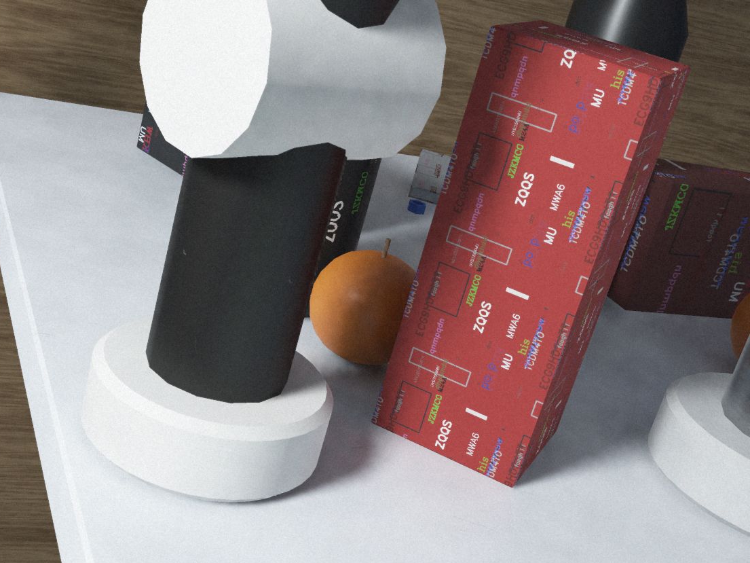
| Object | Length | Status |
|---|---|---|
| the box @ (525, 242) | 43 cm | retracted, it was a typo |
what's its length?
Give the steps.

Distance from the camera ≈ 52.9 cm
Opposite edges: (440, 453), (594, 36)
Size in pixels = sqrt((594 - 440)^2 + (453 - 36)^2) = 445 px
Focal length ≈ 1160 px
Physical size = distance from the camera * size in pixels / focal length = 52.9 * 445 / 1160 = 20.3 cm
